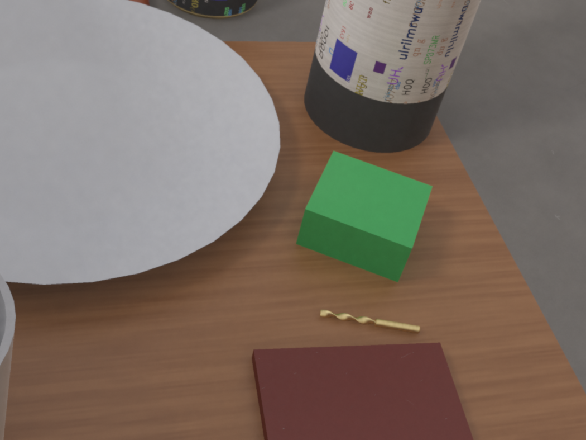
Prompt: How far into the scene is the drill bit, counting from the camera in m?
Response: 0.42 metres

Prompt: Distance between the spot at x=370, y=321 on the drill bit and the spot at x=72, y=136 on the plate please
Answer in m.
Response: 0.204 metres

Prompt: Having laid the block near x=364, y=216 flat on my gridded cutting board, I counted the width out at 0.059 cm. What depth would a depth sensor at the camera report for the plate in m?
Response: 0.477 metres

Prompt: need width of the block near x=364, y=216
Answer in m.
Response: That 0.059 cm doesn't fit this picture. I'd estimate 0.059 metres.

